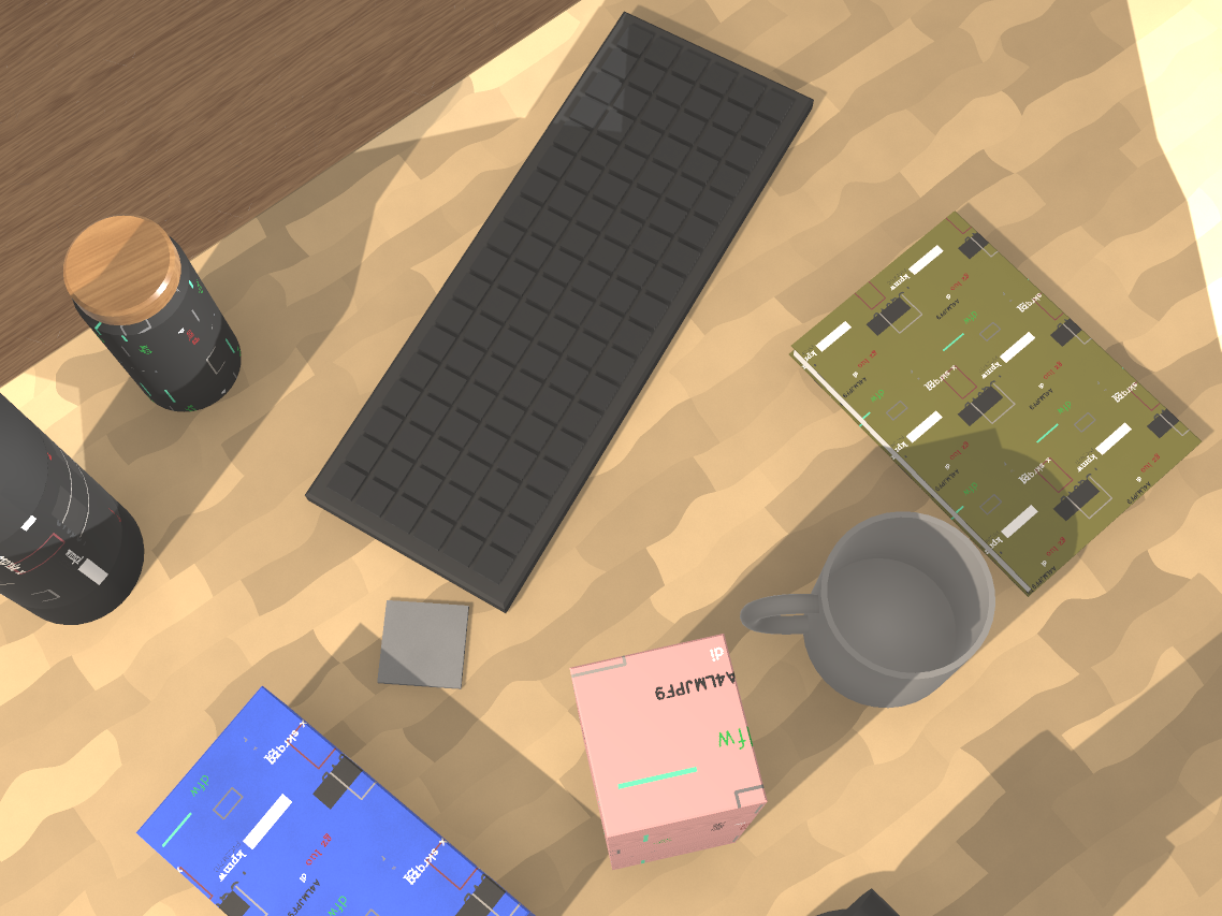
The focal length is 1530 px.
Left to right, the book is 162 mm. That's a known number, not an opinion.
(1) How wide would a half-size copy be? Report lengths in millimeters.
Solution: 81 mm
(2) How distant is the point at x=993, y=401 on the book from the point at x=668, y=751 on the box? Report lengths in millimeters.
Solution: around 419 mm
